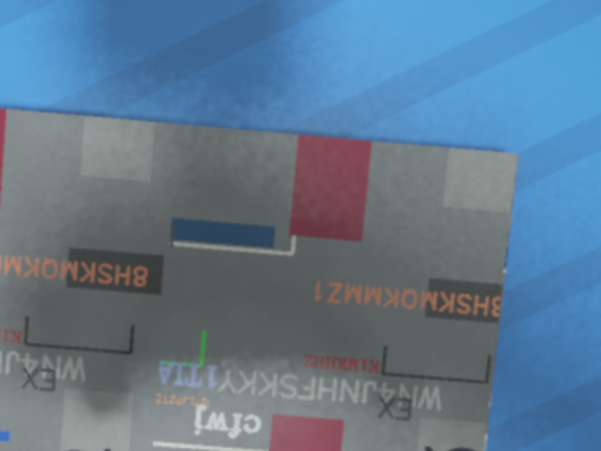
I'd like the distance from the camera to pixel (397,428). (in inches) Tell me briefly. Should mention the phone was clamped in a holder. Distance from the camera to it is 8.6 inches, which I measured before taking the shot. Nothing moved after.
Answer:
It's 8.6 inches.
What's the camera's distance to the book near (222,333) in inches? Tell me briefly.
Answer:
That's 8.2 inches.
